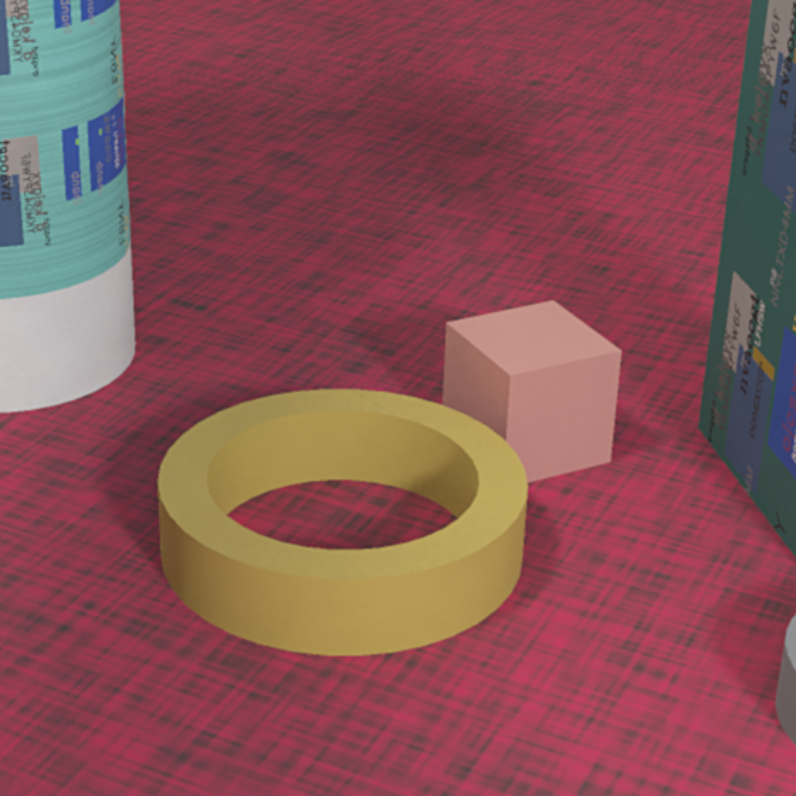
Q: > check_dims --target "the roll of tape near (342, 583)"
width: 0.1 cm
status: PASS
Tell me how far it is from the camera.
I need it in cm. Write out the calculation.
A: 0.1 cm can't be right, so I'll go by the picture.
Real size ~ 9.9 cm
Endpoints: (159, 522), (524, 522)
Apparent size = 524 - 159 = 365 px
Focal length ~ 1820 px
Distance = focal length * real size / apparent size = 1820 * 9.9 / 365 = 49.4 cm
